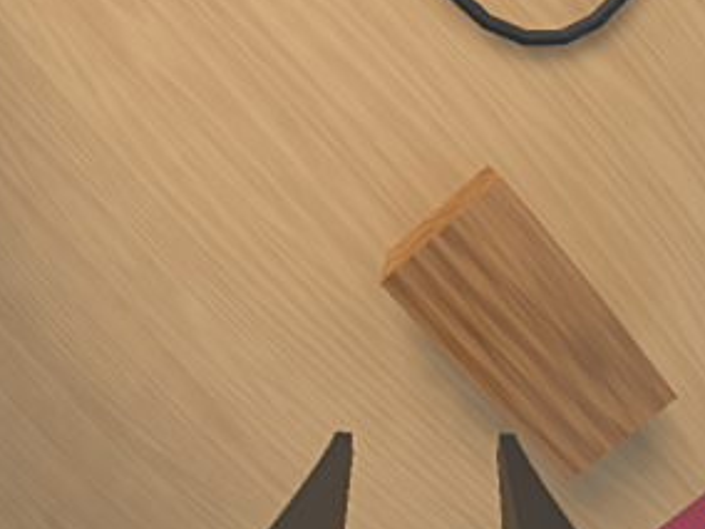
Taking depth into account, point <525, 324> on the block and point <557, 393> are 2.8 centimetres apart.
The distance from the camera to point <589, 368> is 18.8 centimetres.
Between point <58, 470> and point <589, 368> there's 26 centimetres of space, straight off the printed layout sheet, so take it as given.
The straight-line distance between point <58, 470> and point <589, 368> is 26 centimetres.
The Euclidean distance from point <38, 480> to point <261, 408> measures 14.5 centimetres.
